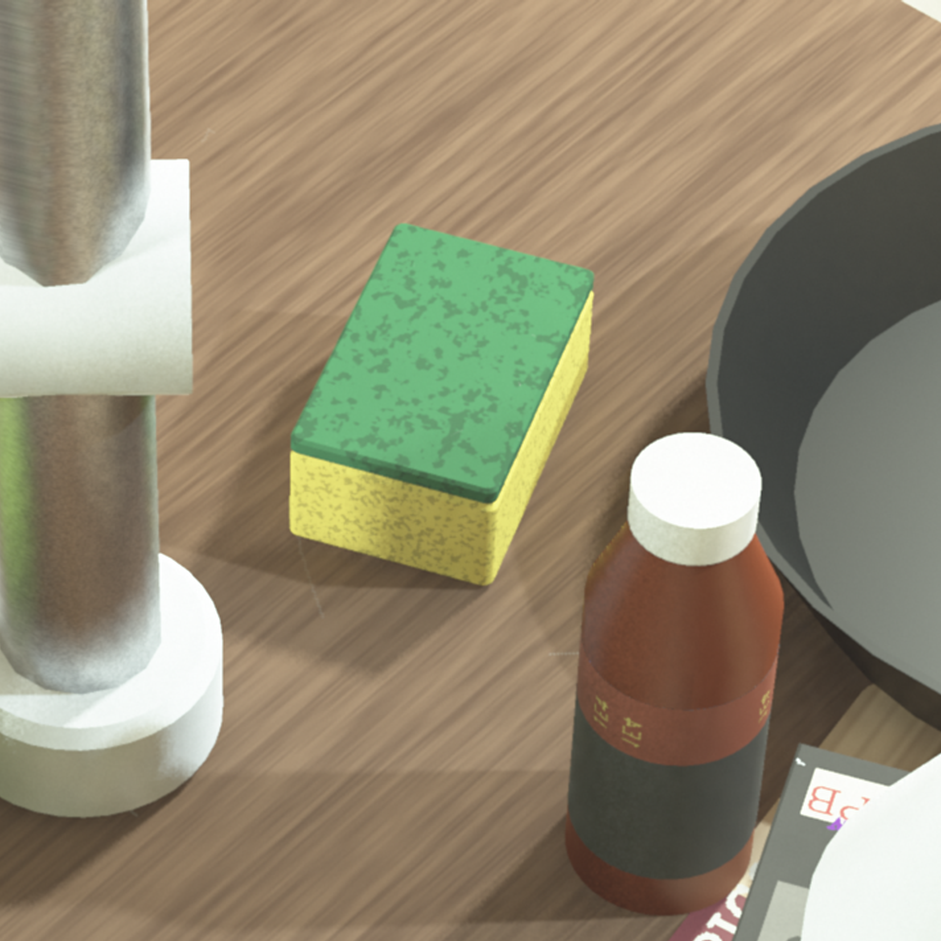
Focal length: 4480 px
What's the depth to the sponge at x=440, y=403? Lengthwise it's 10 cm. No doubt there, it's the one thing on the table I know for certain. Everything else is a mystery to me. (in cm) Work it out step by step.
True size ≈ 10.0 cm (given)
Opposite edges: (371, 554), (507, 249)
Size in pixels = √((507 − 371)² + (554 − 249)²) = 334 px
Depth = focal length × true size / size in pixels = 4480 × 10.0 / 334 = 134.1 cm
